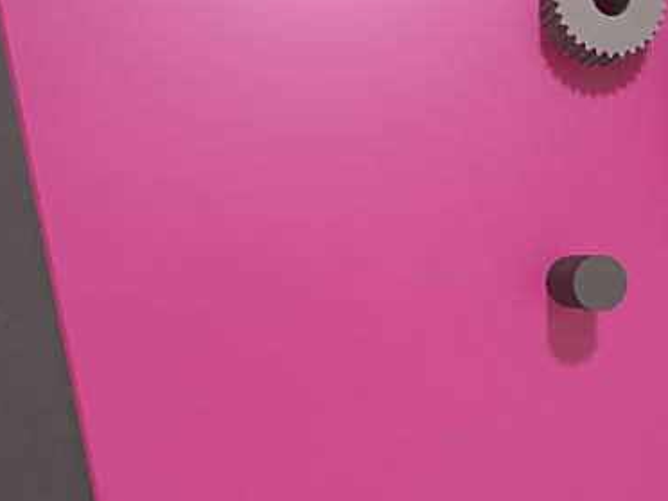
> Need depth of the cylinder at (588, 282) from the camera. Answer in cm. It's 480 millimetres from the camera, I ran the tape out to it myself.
48
